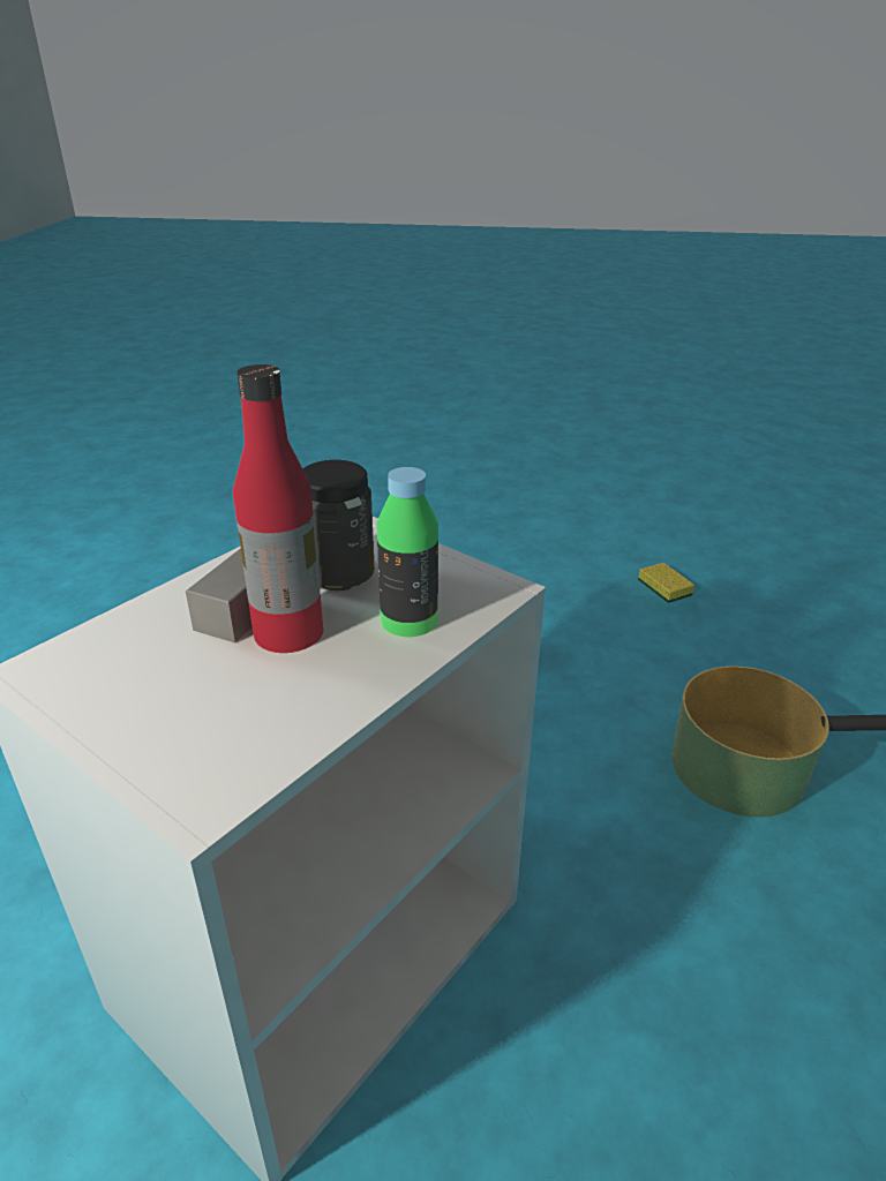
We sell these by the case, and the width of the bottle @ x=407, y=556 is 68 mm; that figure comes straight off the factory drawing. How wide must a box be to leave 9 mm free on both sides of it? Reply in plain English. Going by the figure you gave, it's 86 mm.
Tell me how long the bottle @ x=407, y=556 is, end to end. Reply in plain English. 202 mm end to end.
